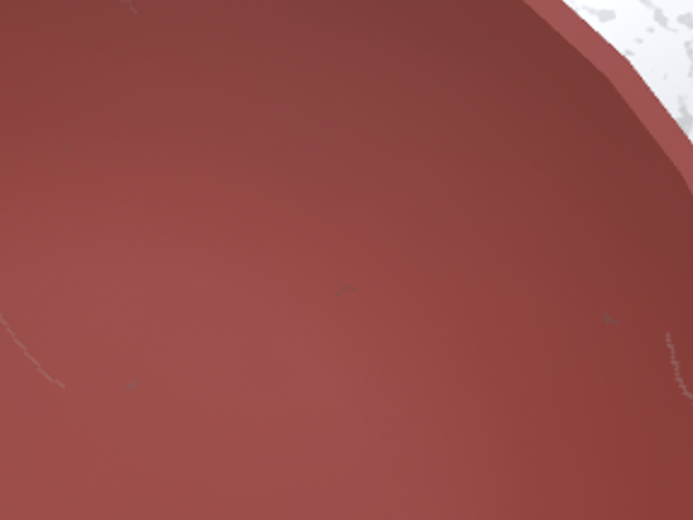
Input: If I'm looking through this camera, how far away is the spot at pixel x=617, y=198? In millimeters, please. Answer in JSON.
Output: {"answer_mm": 177}
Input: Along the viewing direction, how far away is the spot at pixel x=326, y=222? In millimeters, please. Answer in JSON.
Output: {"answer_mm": 196}
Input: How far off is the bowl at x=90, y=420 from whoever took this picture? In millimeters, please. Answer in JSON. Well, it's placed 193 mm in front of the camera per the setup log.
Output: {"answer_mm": 193}
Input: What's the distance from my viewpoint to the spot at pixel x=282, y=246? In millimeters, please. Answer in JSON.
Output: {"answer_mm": 197}
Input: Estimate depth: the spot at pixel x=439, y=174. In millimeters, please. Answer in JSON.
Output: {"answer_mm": 189}
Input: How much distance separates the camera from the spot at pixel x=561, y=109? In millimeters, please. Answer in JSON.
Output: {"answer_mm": 177}
